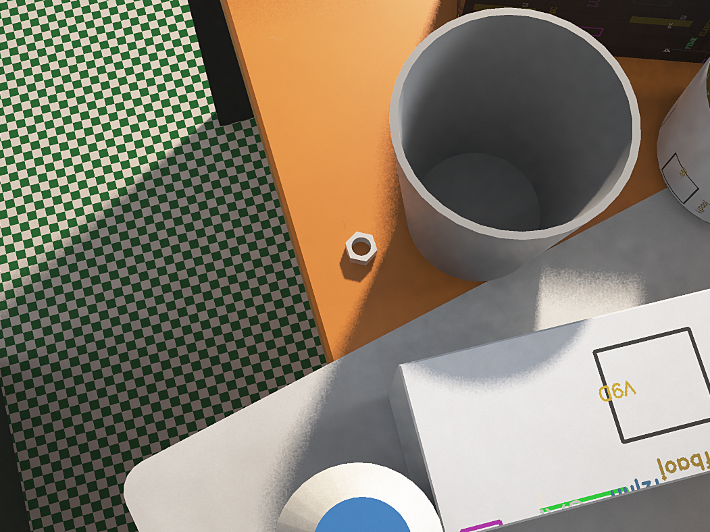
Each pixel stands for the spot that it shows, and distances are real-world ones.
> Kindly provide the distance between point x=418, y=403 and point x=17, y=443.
882mm
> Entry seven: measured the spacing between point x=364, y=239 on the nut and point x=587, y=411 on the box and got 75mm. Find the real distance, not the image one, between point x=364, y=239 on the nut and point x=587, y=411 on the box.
75mm
